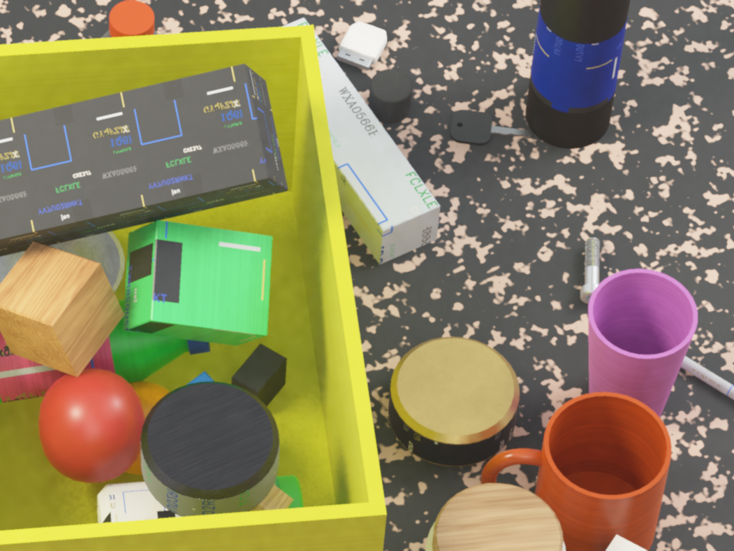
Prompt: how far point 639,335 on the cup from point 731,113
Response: Estimated: 0.24 m.

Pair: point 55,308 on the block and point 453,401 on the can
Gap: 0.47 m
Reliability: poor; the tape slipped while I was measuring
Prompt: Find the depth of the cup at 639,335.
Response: The cup at 639,335 sits about 2.53 m away.

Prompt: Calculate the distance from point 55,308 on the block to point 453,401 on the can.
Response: About 0.29 m, straight-line.

